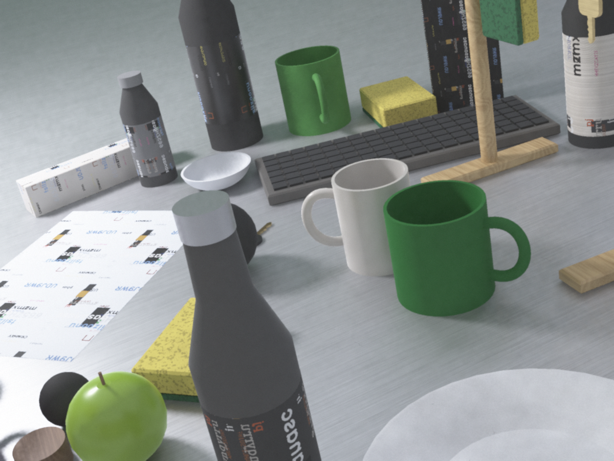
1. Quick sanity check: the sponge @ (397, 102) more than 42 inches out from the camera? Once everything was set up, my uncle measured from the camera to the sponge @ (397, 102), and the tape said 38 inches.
No
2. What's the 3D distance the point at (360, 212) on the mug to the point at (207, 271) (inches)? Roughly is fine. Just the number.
12
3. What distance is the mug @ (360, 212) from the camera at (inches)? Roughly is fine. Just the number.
26
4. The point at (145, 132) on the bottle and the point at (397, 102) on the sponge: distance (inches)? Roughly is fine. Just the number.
11
